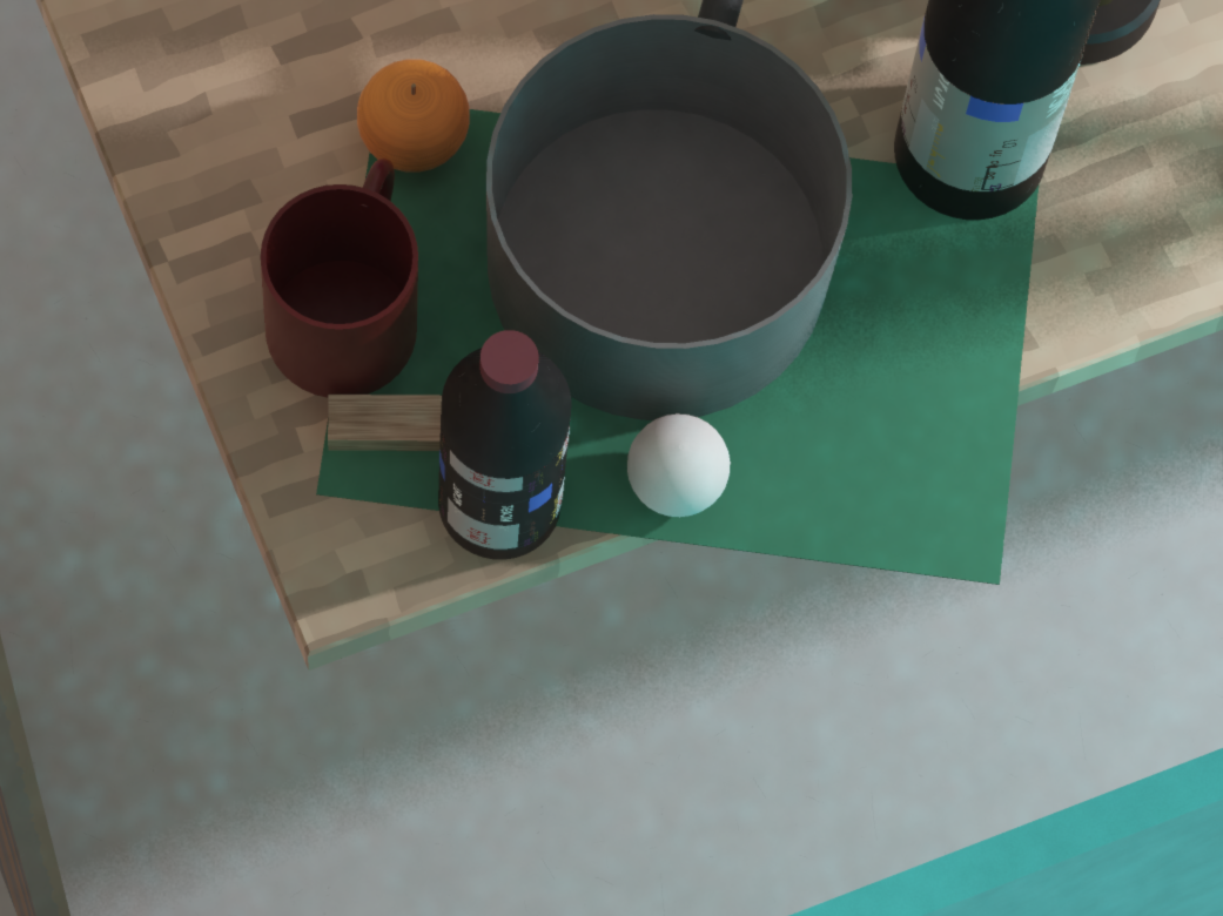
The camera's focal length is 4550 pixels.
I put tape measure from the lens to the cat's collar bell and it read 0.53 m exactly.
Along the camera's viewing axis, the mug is 2.58 m out.
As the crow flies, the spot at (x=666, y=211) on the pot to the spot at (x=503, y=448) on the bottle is 0.28 m.
